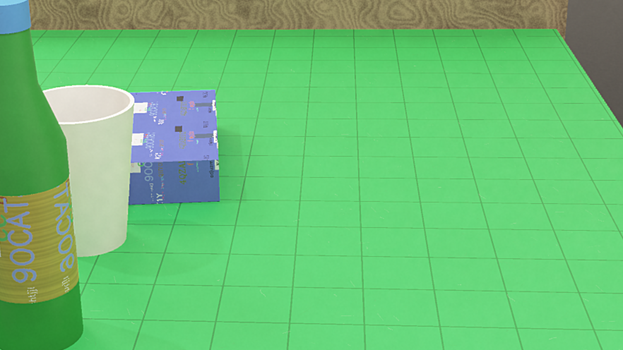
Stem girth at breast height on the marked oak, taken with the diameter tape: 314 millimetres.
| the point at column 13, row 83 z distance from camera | 657 millimetres |
